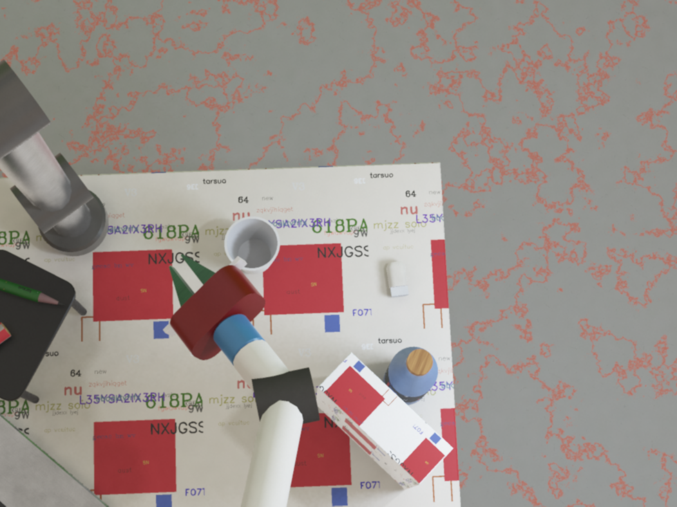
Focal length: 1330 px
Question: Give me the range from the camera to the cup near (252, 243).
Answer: 1.8 m

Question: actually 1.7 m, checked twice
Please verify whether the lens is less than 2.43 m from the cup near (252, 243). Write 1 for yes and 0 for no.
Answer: 1

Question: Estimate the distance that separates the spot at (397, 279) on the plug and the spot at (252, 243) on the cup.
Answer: 0.19 m

